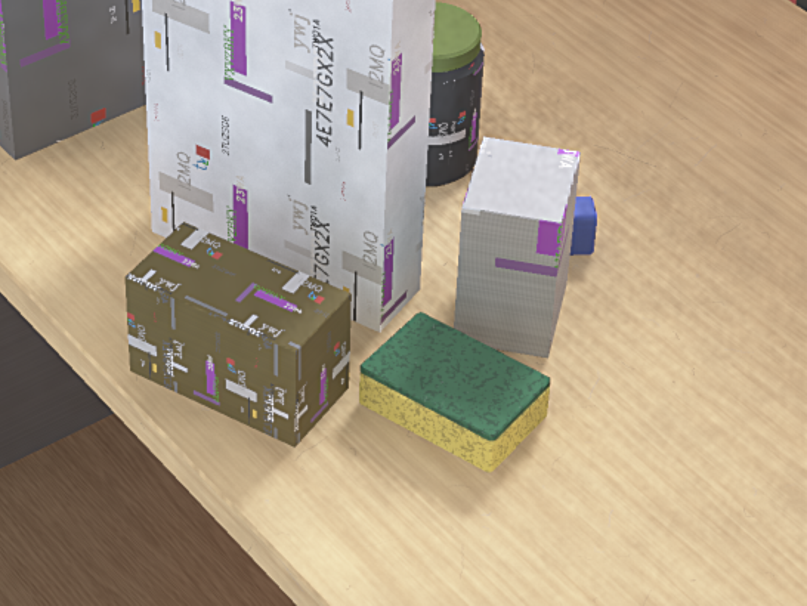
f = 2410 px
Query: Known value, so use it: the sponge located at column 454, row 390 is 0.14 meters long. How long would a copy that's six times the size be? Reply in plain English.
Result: That would be 0.84 meters.
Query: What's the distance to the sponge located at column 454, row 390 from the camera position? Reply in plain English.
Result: The camera is 1.91 meters from the sponge located at column 454, row 390.
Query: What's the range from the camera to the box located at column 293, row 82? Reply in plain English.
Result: 1.91 meters.
